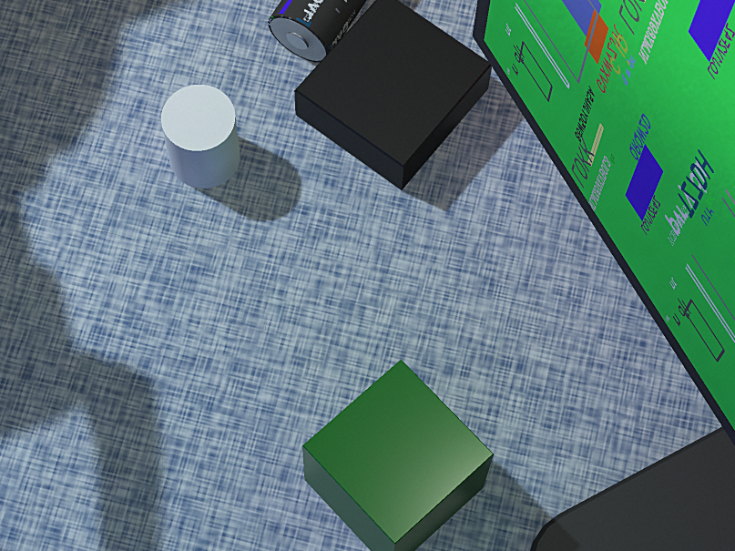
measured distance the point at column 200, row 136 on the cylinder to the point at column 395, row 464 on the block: 0.173 m
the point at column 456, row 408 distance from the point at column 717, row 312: 0.165 m
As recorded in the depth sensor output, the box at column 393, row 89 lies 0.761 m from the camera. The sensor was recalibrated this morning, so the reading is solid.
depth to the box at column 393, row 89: 0.761 m
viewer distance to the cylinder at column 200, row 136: 0.736 m
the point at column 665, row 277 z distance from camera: 0.629 m
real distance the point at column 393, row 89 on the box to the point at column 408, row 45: 0.023 m
